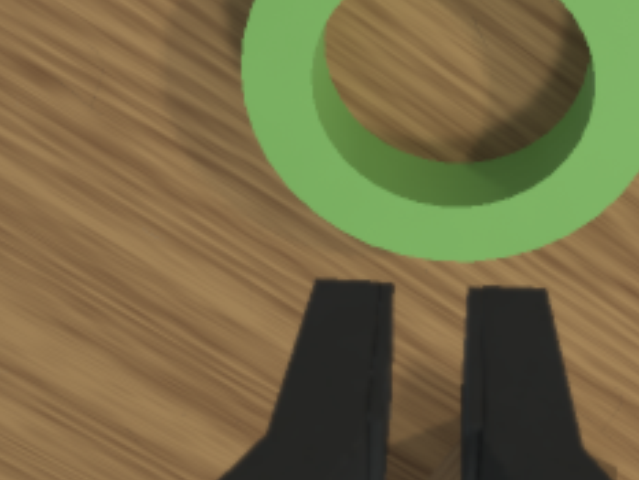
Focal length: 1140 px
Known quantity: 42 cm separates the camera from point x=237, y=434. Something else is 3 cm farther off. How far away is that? 45 cm
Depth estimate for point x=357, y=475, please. ~10.9 cm
